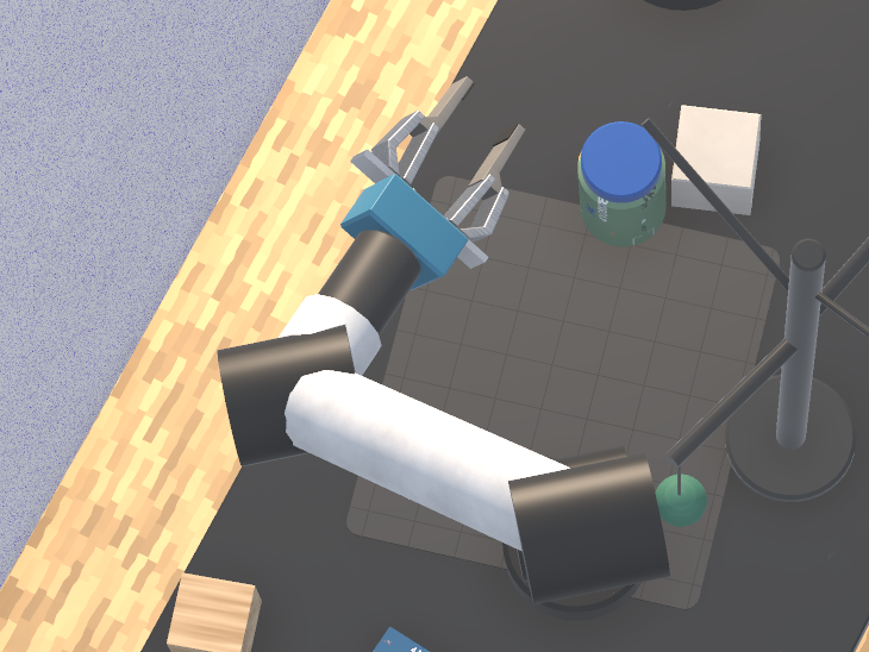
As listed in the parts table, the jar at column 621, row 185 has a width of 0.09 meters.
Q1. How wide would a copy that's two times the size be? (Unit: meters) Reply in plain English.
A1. That would be 0.18 meters.

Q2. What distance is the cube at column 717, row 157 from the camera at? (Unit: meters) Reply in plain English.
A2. The cube at column 717, row 157 is at a depth of 4.21 meters.

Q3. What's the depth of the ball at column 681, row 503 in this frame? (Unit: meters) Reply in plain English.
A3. The distance between the lens and the ball at column 681, row 503 is 3.96 meters.

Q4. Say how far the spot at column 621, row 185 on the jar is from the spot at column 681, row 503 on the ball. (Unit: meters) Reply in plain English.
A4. The straight-line distance between the spot at column 621, row 185 on the jar and the spot at column 681, row 503 on the ball is 0.38 meters.

